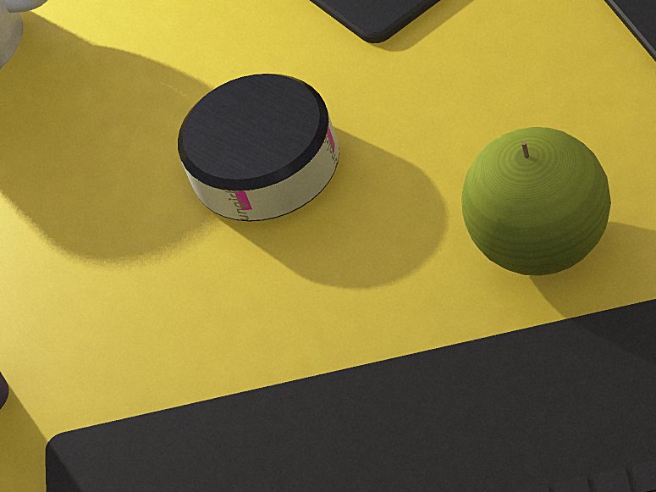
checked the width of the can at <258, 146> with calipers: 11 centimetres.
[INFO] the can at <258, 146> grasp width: 11 centimetres
